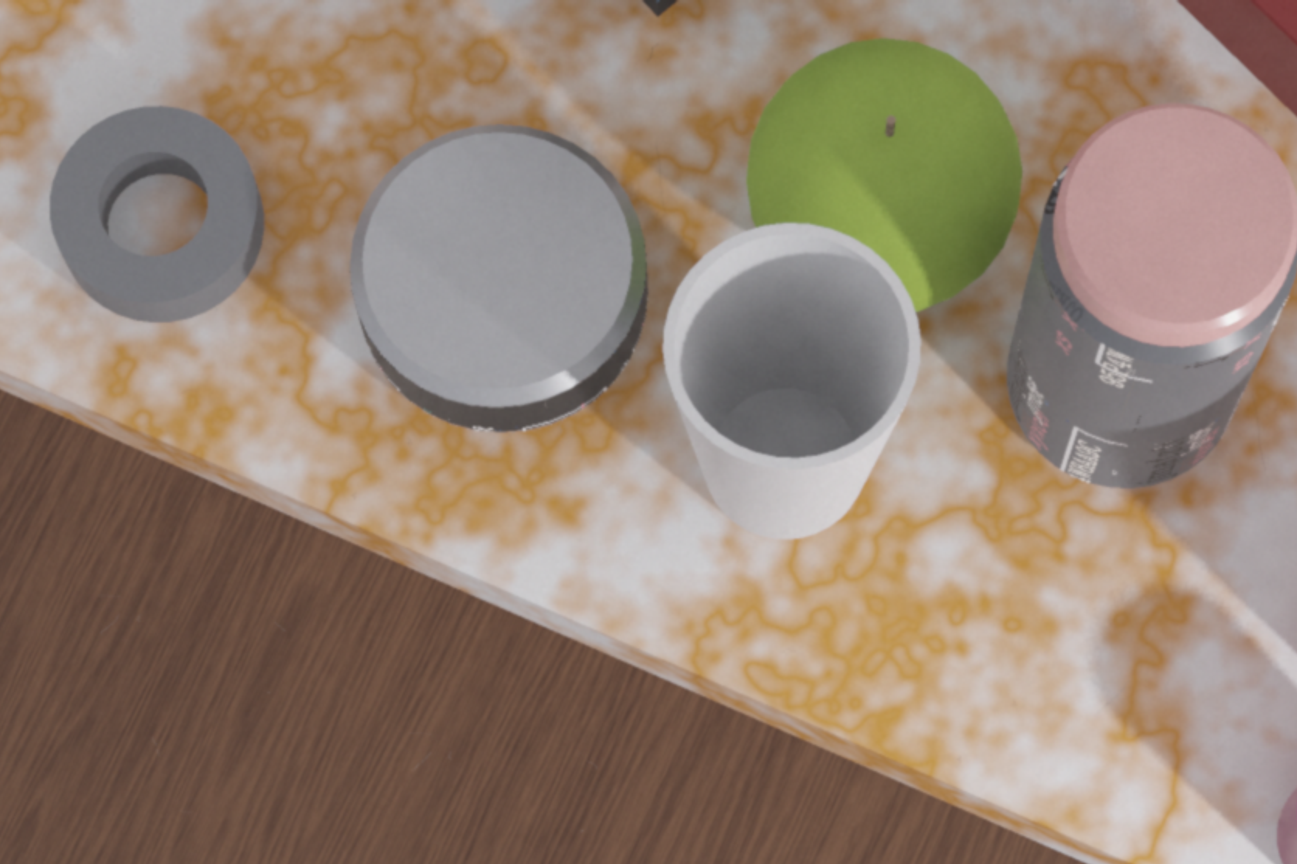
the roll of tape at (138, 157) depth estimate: 113.2 centimeters
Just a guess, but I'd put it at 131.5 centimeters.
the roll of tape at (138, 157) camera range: 113.2 centimeters
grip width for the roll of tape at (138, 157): 6 centimeters
